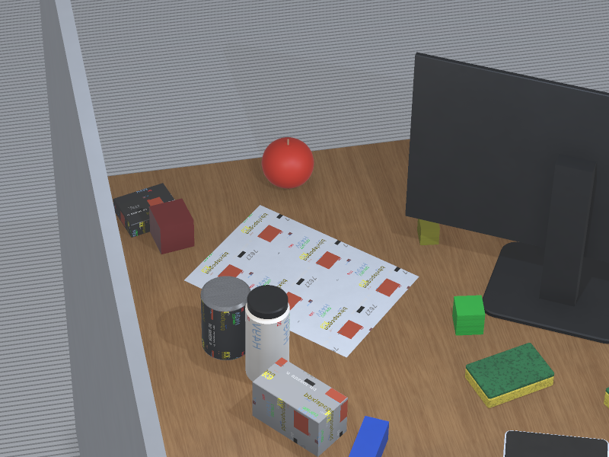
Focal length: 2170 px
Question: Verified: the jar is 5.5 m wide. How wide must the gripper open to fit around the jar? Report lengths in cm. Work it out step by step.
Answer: 5.5 m can't be right, so I'll go by the picture.
Distance ≈ 311.8 cm
Endpoints: (245, 333), (288, 333)
Span in pixels = 288 − 245 = 43 px
Real span = distance × span in pixels / focal length = 311.8 × 43 / 2170 = 6.2 cm
